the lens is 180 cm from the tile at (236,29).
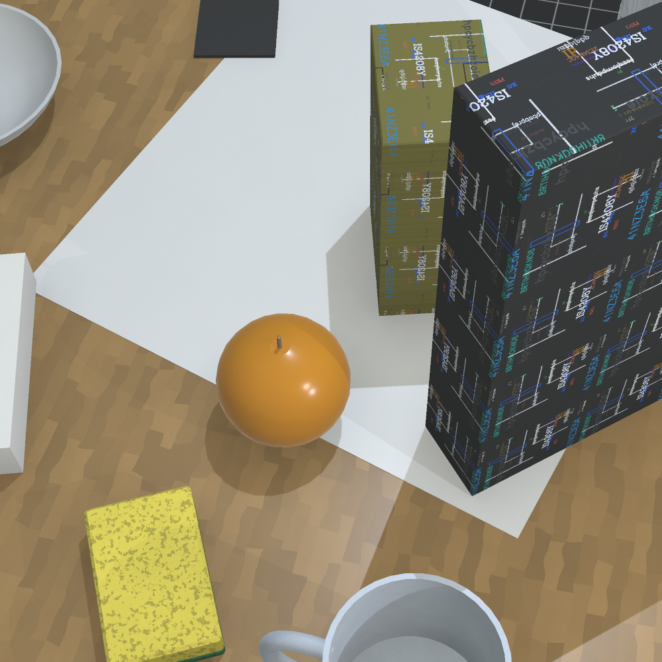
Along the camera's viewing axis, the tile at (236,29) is 180 cm out.
